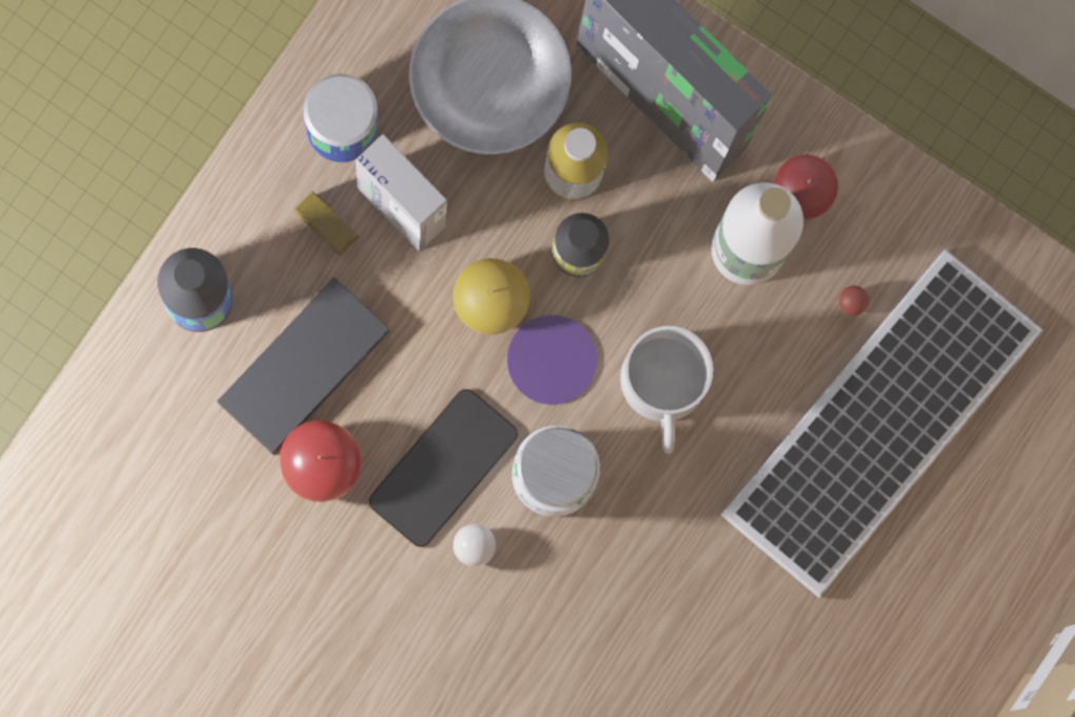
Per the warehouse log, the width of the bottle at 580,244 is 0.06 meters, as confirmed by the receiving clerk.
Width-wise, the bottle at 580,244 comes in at 0.06 meters.
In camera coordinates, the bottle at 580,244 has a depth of 4.4 meters.
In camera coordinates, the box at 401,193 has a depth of 4.33 meters.
